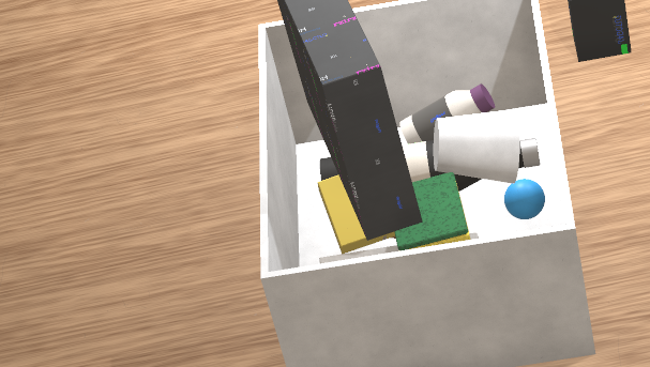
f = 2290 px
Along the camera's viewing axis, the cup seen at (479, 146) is 7.5 feet out.
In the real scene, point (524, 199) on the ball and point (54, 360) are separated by 1.7 feet, point to point.
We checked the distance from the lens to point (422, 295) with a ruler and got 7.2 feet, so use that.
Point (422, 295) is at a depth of 7.2 feet.
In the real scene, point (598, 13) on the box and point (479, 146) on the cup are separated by 1.1 feet, point to point.
